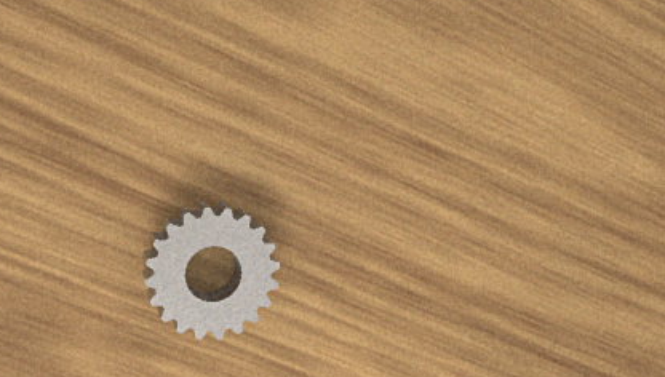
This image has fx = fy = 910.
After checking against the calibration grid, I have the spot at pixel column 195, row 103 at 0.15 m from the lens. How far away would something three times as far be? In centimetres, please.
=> 45 centimeters
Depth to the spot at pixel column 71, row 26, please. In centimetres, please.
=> Around 14.3 centimeters
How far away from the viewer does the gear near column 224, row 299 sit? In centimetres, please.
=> Around 14.9 centimeters
